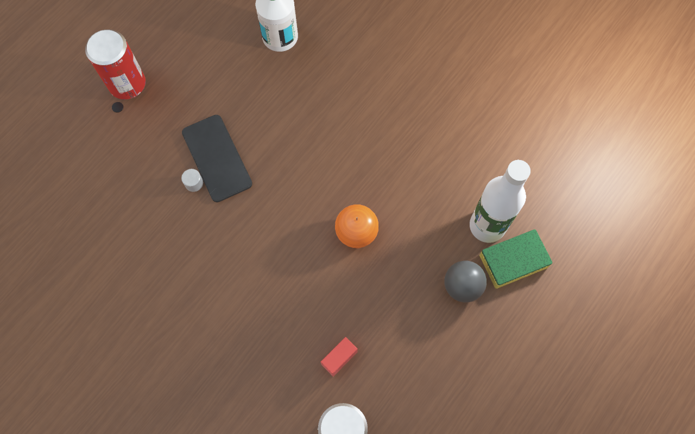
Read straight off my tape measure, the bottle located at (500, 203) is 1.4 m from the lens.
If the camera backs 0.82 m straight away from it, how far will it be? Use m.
2.22 m
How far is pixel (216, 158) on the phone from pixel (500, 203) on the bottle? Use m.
about 0.658 m
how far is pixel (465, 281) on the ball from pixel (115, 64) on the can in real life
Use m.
about 0.888 m
